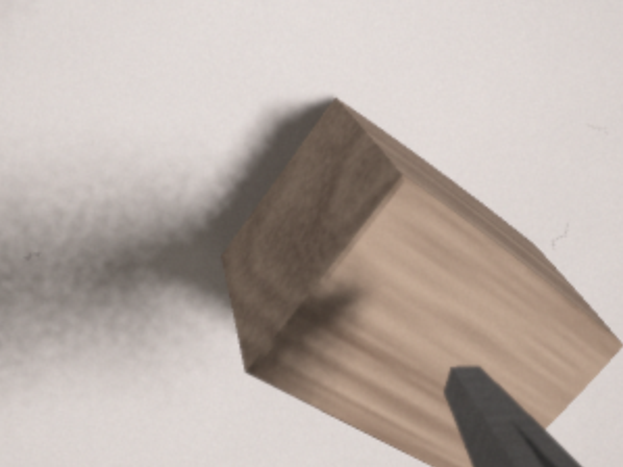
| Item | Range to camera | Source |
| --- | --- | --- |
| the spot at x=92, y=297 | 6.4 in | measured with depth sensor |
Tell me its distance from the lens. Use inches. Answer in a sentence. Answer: It's 6.4 in away.
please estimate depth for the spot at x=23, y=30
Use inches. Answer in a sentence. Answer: That's 5.3 in.
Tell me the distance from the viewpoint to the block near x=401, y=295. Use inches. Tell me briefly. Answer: Depth: 4.9 in.
